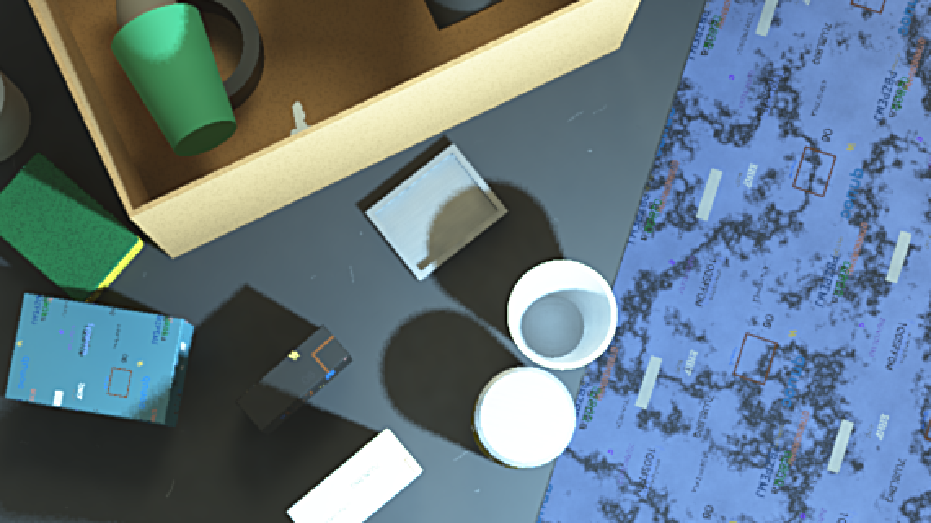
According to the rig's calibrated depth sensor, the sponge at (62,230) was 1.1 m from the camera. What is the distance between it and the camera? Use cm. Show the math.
Distance = 110.0 cm, as given
There's nothing to calculate: the depth is 110.0 cm.
